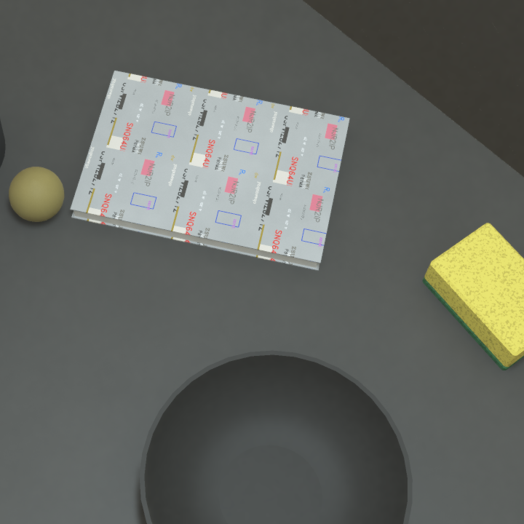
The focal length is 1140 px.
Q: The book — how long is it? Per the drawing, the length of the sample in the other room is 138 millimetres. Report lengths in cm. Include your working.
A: Depth ≈ 84.4 cm
Opposite edges: (90, 145), (333, 194)
Apparent size = √((333 - 90)² + (194 - 145)²) = 248 px
True size = depth · apparent size / focal length = 84.4 · 248 / 1140 = 18.4 cm
